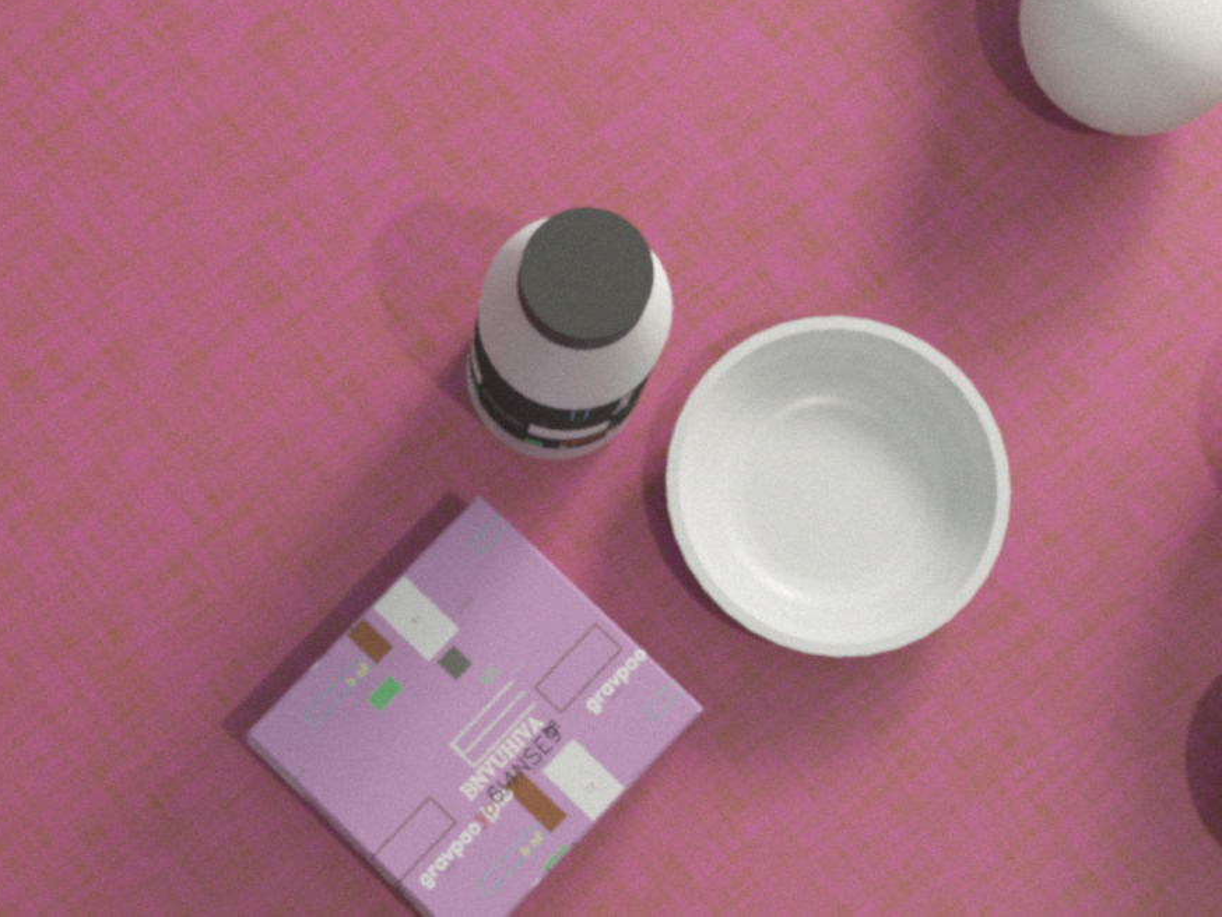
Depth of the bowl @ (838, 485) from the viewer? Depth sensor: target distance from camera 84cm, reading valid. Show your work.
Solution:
Distance = 84.0 cm (given)
No estimate is needed, so the answer is 84.0 cm.
